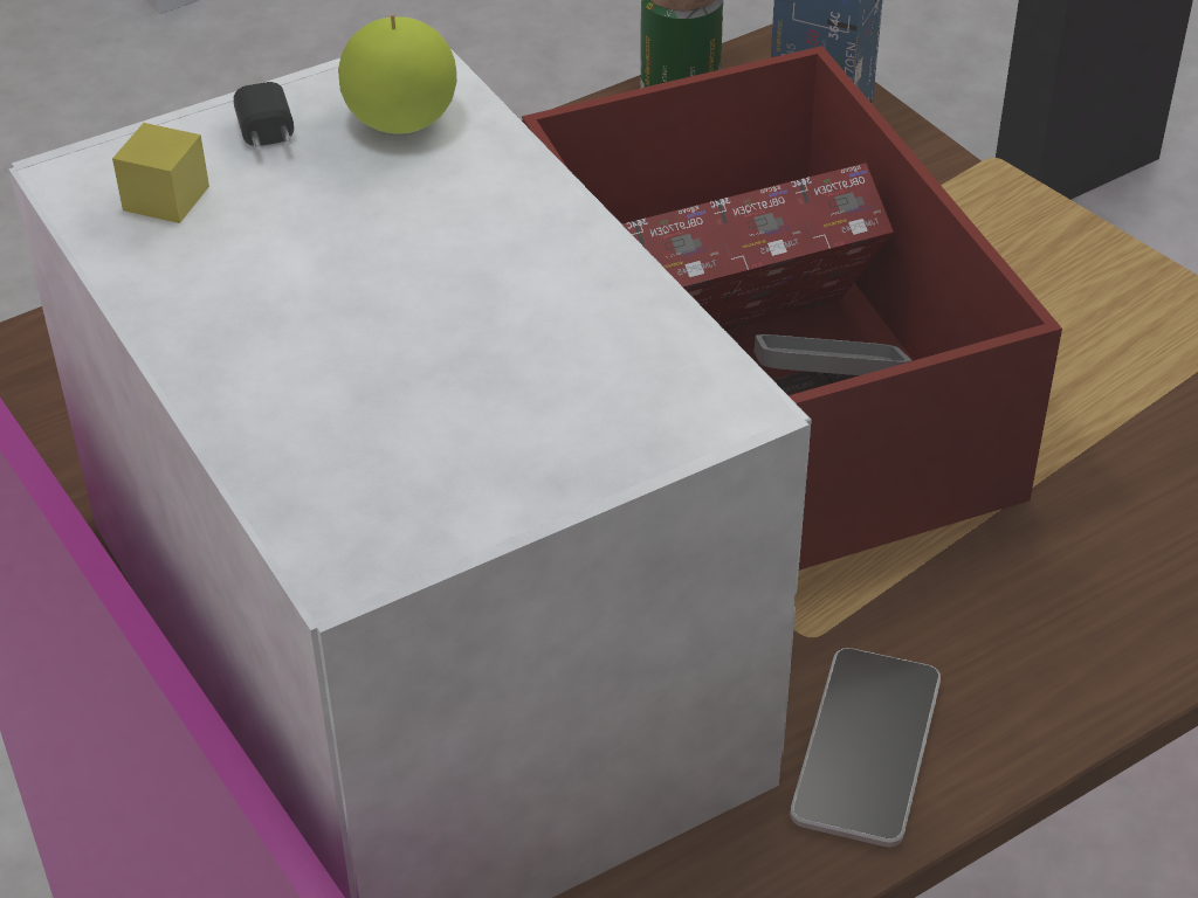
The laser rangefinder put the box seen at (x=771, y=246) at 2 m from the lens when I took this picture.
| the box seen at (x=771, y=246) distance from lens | 2 m |
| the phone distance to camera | 1.8 m |
